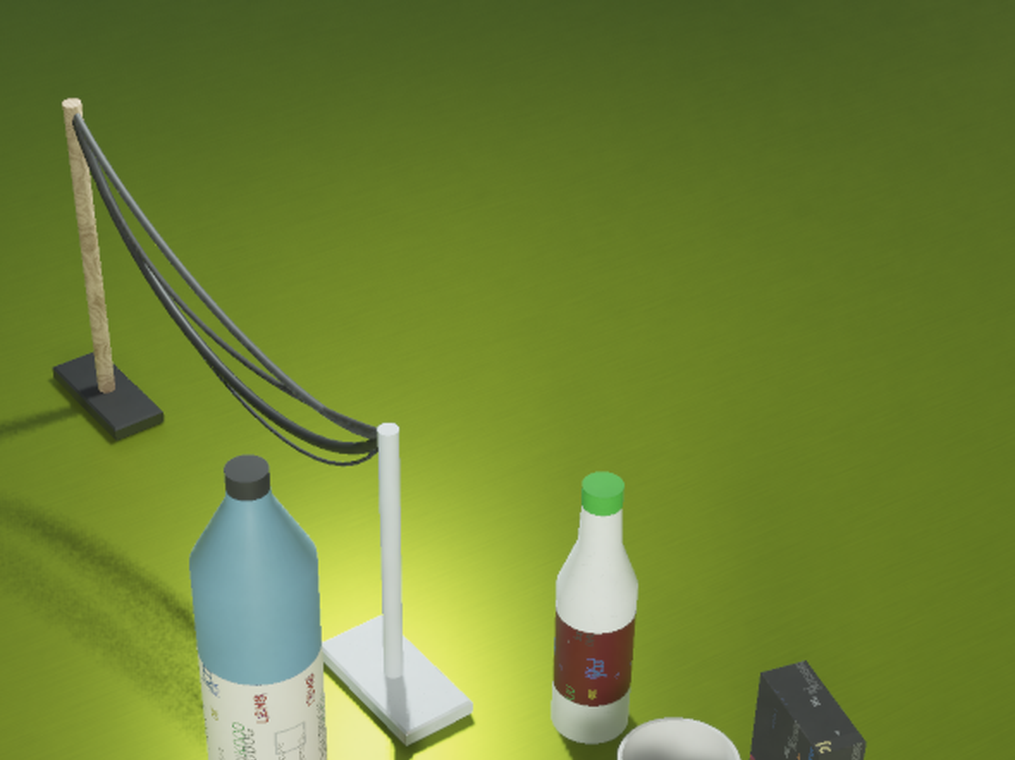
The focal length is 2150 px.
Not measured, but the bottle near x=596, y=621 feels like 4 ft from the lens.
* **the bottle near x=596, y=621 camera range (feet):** 5
